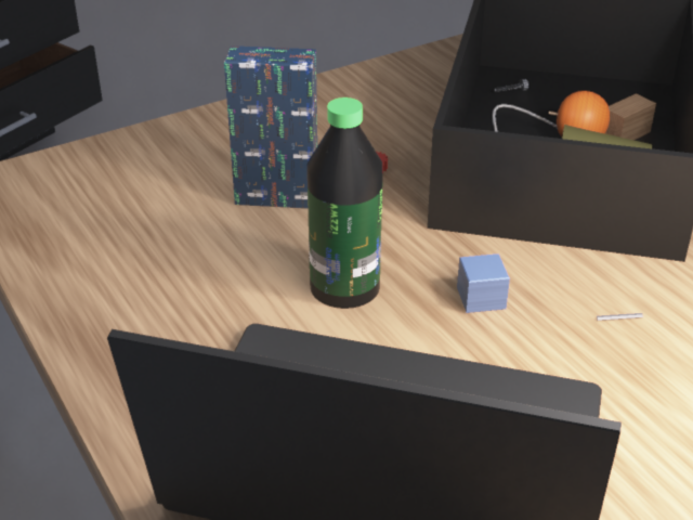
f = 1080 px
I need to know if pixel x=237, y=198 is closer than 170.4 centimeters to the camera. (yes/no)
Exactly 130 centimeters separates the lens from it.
Yes
